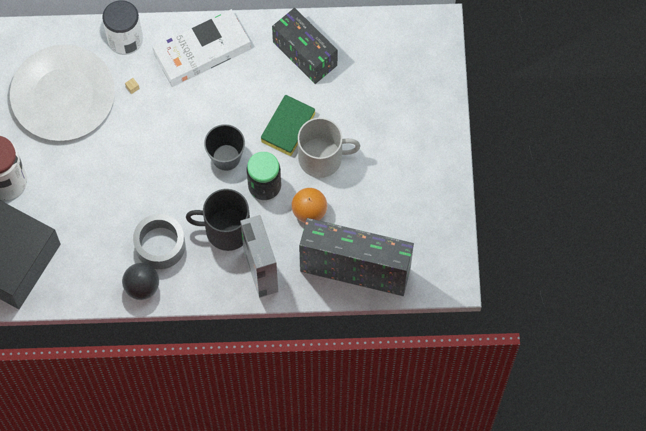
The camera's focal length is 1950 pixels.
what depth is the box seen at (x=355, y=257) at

About 374 centimetres from the camera.

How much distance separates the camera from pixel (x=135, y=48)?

Around 405 centimetres.

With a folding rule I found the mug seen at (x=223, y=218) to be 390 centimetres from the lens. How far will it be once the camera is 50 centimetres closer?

That would be 340 centimetres.

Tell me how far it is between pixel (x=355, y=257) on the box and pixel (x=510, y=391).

Straight line: 111 centimetres.

